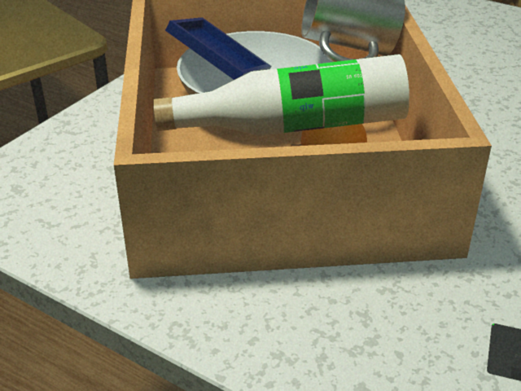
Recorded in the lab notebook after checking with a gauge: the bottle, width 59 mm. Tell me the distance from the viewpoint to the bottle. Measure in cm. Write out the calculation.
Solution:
Physical size: about 5.9 cm, as given
Opposite edges: (277, 68), (285, 132)
Size in pixels = sqrt((285 - 277)^2 + (132 - 68)^2) = 64 px
Focal length: about 750 px
Depth = focal length * physical size / size in pixels = 750 * 5.9 / 64 = 69.1 cm
